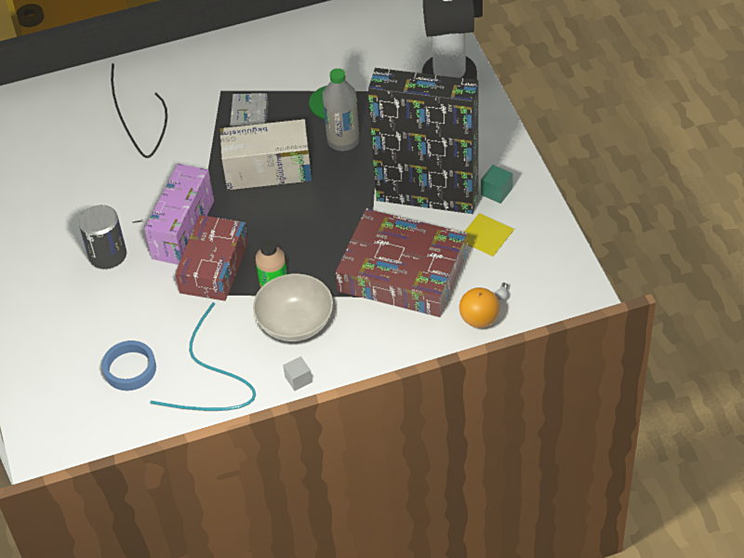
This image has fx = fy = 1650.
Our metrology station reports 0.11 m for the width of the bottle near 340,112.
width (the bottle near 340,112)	0.11 m
